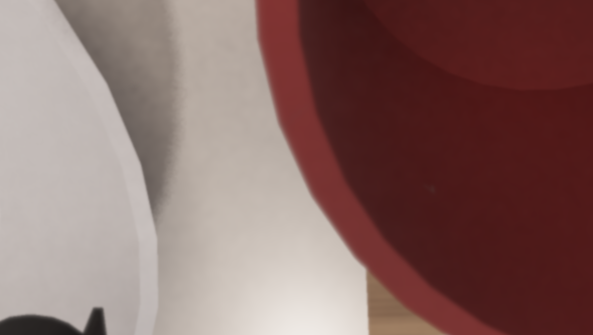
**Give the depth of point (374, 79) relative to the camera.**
9.7 centimeters

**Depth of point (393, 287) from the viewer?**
6.6 centimeters

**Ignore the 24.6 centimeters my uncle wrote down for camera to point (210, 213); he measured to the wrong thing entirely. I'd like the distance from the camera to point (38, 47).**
11.6 centimeters

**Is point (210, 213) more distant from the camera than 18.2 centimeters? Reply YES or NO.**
NO

